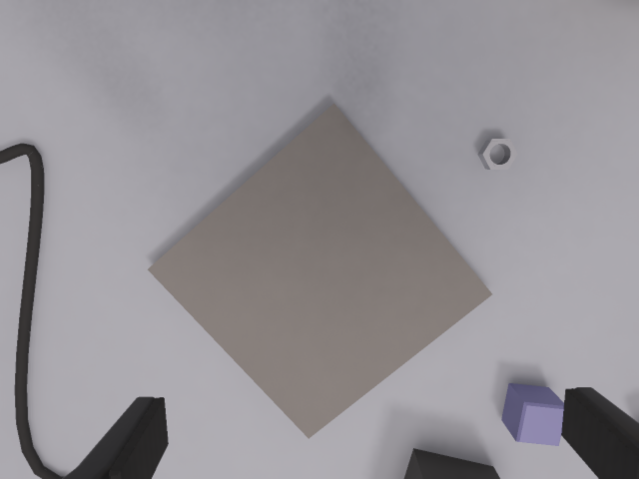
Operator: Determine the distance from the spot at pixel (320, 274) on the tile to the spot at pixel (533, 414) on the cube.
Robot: About 111 mm
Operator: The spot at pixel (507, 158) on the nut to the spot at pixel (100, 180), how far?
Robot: About 177 mm
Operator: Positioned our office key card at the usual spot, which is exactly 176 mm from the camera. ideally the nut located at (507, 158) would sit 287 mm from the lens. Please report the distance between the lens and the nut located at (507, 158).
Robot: About 200 mm
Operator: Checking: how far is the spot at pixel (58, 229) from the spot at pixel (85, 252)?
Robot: About 16 mm
